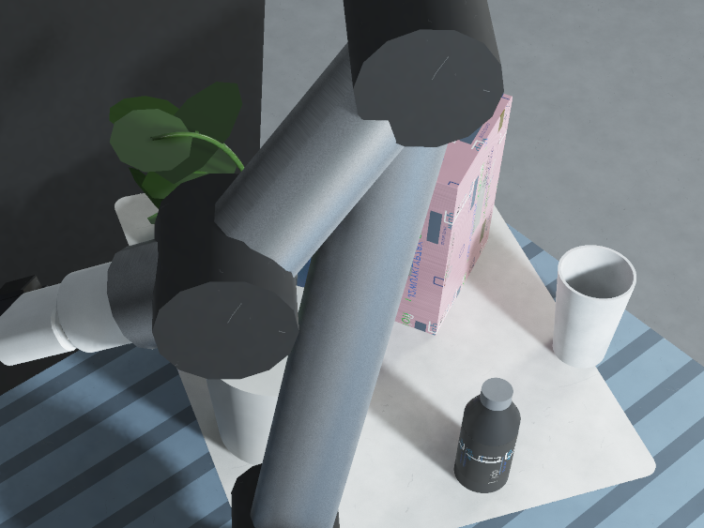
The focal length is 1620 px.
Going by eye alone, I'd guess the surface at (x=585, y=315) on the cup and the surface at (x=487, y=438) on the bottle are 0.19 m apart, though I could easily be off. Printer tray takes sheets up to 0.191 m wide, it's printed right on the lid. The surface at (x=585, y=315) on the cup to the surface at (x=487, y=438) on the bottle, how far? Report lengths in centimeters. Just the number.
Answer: 19.6
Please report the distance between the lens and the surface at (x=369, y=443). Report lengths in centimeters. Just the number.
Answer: 161.6
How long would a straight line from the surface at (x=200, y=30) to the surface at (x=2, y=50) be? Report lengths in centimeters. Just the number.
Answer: 29.6
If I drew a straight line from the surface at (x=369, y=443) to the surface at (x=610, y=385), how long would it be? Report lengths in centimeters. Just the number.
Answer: 27
